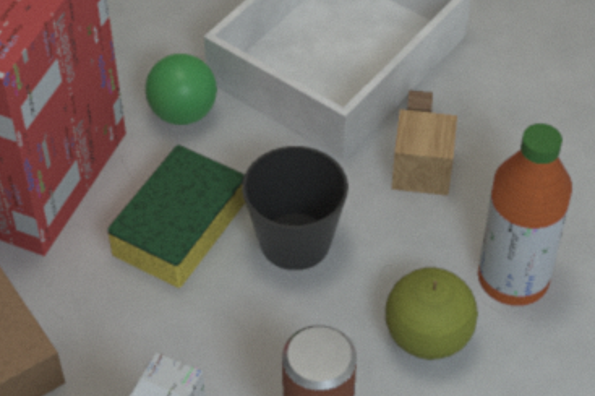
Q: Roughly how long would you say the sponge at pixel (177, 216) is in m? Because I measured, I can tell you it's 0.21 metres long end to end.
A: 0.21 metres
